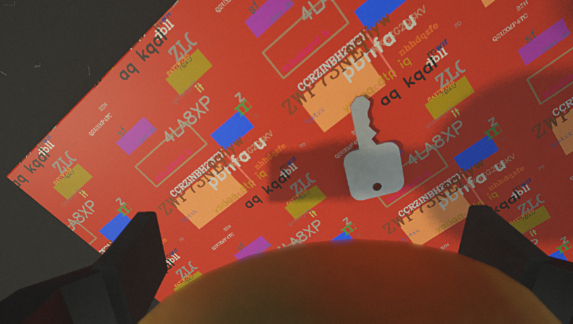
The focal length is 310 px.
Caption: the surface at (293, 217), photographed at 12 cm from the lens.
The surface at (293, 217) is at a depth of 12 cm.
